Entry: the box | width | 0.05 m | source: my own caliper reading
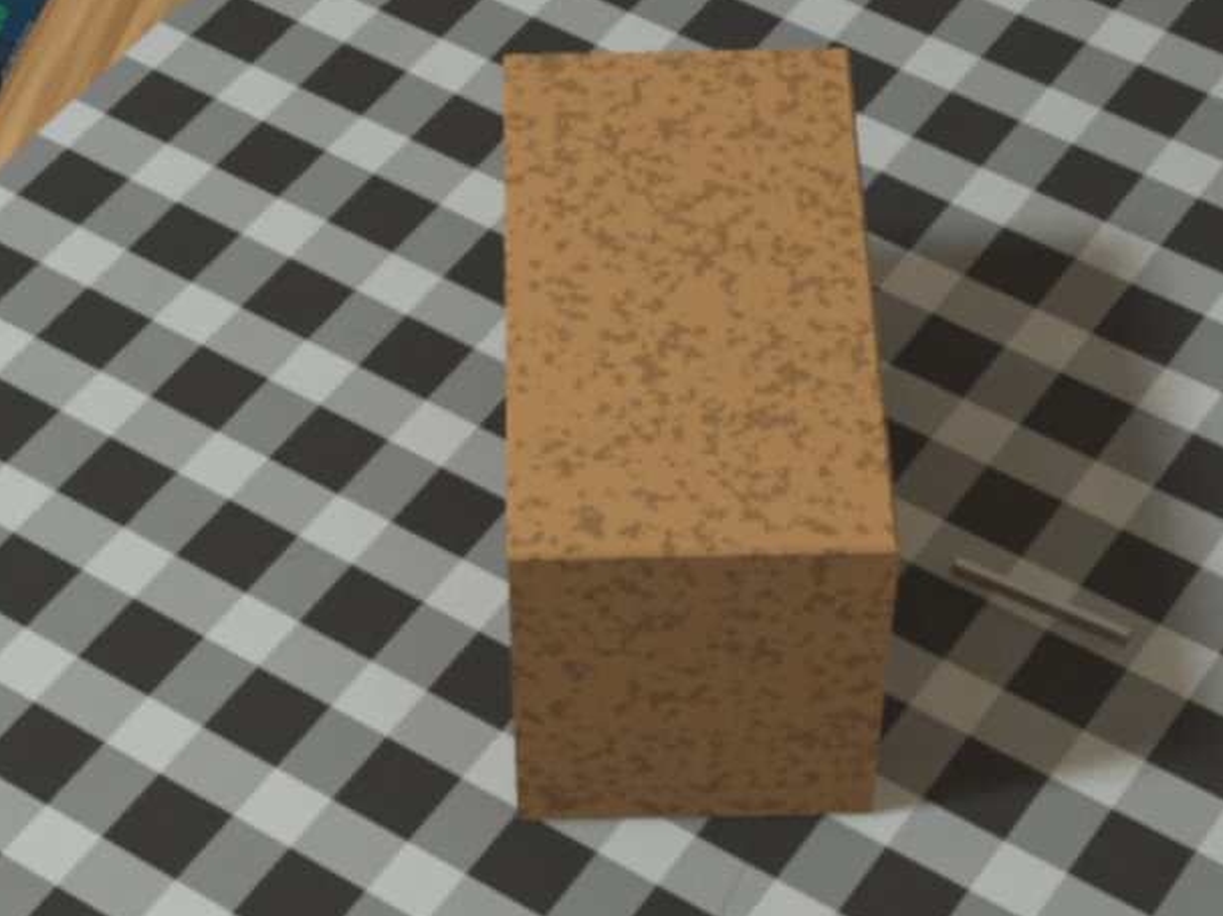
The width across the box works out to 0.05 m.
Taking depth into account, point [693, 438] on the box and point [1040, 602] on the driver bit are 0.08 m apart.
